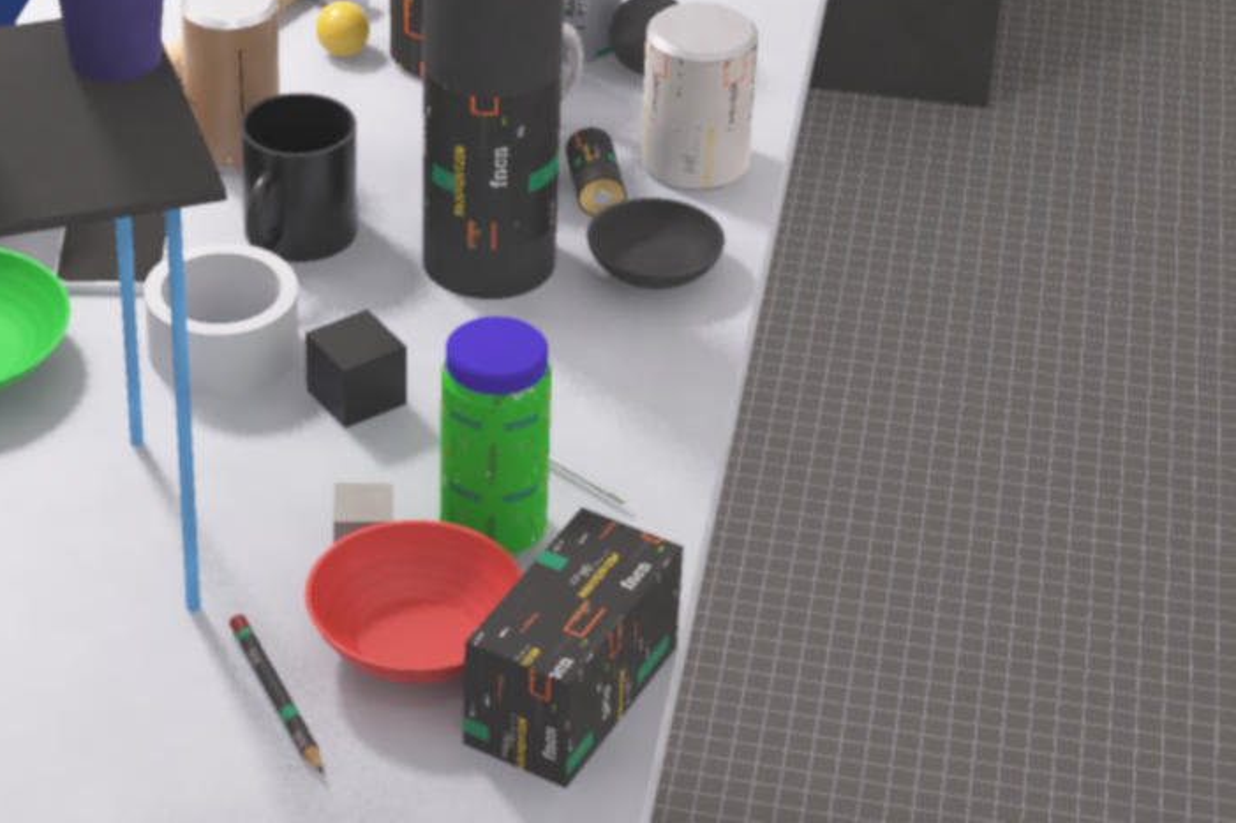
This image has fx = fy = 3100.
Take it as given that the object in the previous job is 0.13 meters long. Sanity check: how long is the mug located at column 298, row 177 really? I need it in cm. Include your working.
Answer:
Depth ≈ 204.9 cm
Edge pixels: (298, 92), (298, 261)
Size in the image = 261 − 92 = 169 px
Physical size = depth × size in the image ÷ focal length = 204.9 × 169 ÷ 3100 = 11.2 cm
